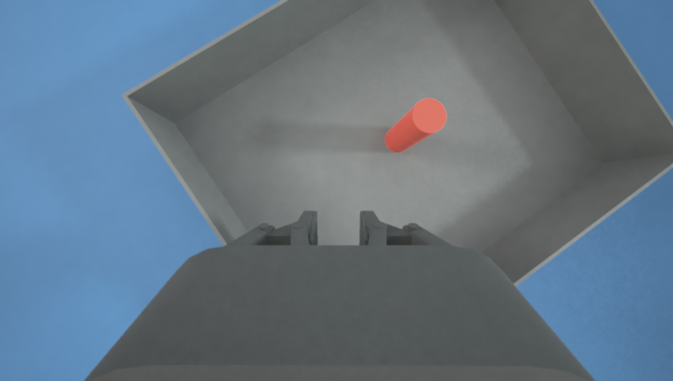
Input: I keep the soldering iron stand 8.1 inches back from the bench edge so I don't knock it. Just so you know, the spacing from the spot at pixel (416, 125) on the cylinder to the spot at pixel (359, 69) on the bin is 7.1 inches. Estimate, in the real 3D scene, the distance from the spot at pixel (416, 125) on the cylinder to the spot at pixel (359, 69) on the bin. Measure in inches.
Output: 7.1
